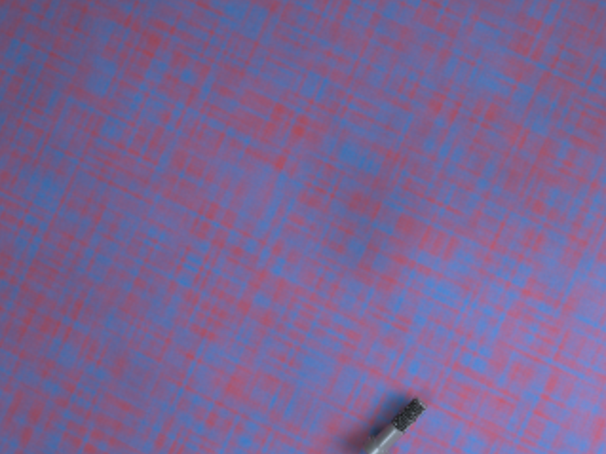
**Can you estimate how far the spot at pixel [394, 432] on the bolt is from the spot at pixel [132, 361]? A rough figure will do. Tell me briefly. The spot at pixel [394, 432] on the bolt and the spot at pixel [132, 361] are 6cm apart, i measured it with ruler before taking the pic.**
6cm, going by the figure you gave.

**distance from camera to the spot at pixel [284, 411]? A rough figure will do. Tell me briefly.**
19cm.

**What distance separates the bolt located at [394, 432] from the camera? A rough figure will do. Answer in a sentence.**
The depth is 18cm.

